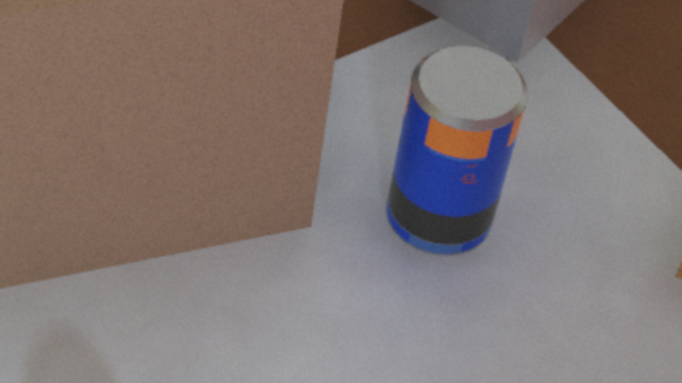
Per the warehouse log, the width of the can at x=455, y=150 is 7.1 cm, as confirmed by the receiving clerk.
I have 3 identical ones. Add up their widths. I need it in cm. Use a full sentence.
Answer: Going by the figure you gave, it's 21.3 cm.
